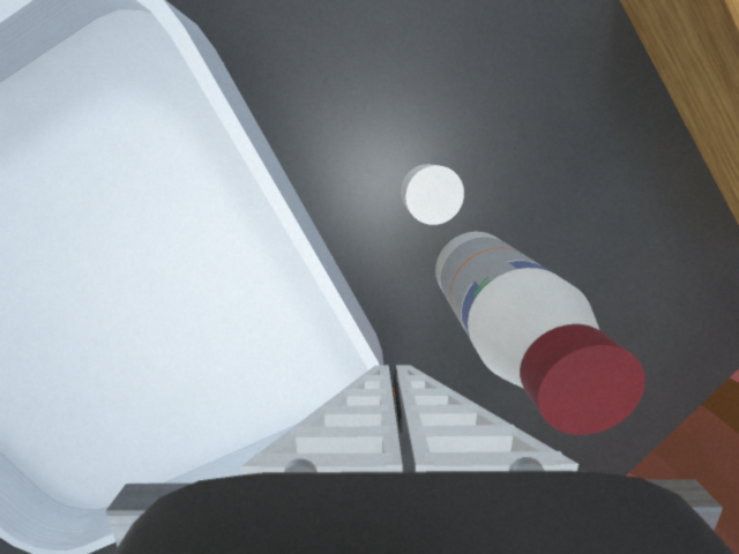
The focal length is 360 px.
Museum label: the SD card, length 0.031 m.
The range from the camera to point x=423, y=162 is 0.194 m.
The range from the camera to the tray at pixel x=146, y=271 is 0.208 m.
